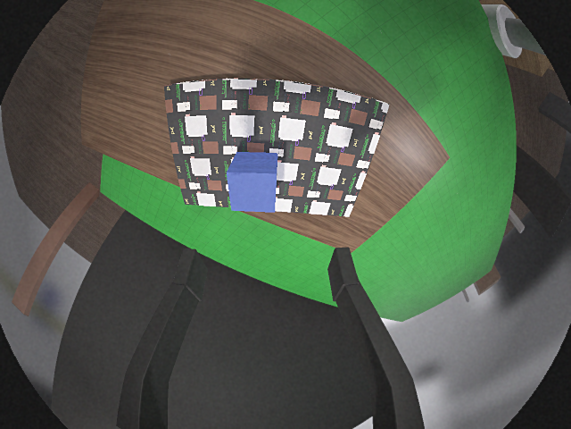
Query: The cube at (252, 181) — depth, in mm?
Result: 171
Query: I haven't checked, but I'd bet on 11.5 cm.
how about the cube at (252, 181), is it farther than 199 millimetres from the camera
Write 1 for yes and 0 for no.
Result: 0
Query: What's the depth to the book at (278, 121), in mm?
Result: 176
